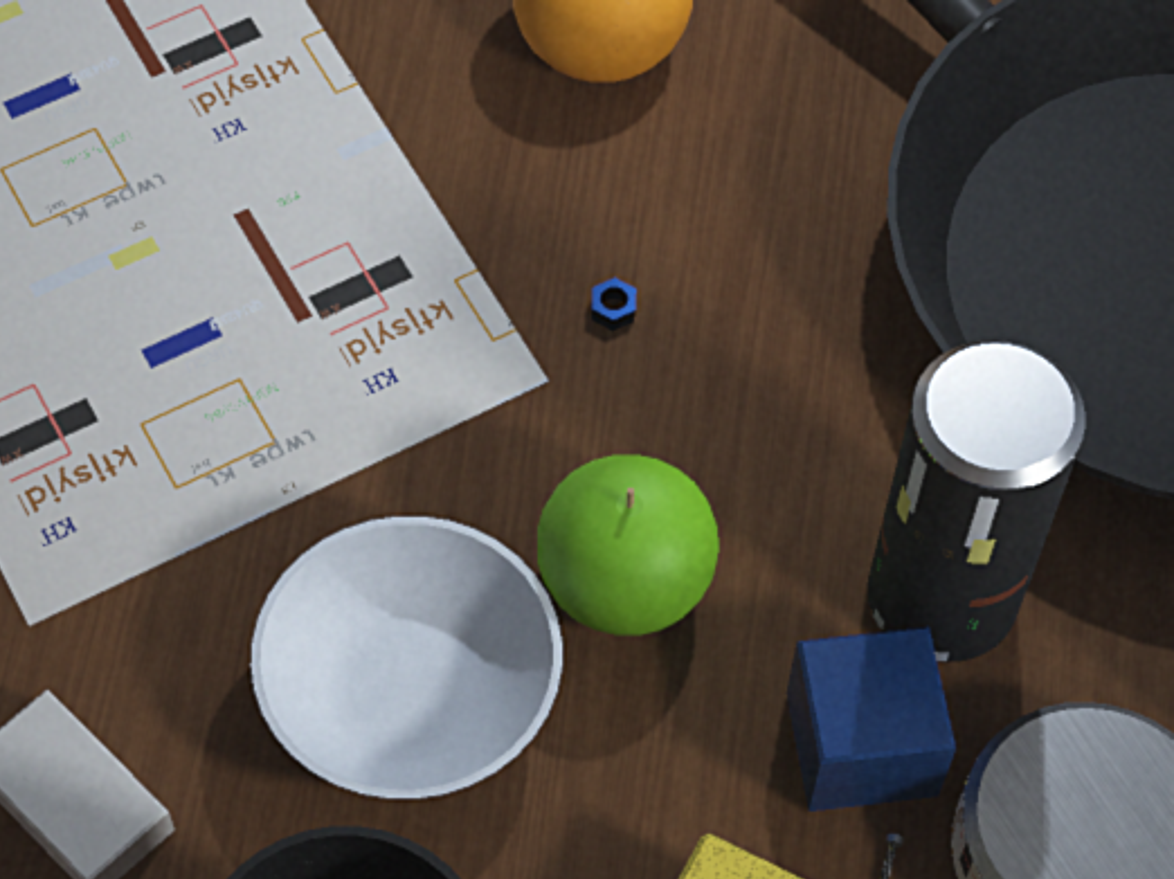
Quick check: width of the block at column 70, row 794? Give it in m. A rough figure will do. 0.04 m
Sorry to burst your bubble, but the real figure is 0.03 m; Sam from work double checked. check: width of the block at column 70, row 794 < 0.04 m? Yep
